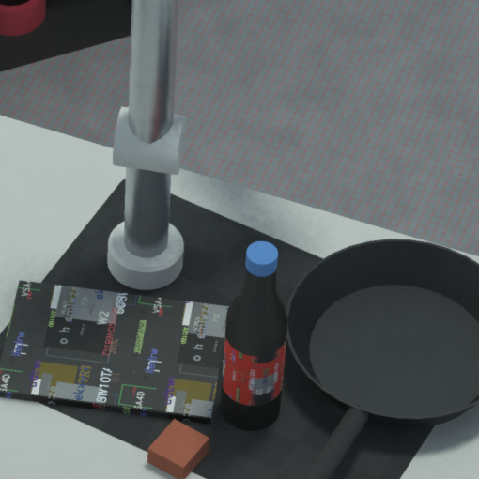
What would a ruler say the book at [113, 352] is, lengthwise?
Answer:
0.22 m
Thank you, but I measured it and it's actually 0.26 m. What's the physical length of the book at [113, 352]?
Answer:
0.26 m
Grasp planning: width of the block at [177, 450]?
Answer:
0.06 m
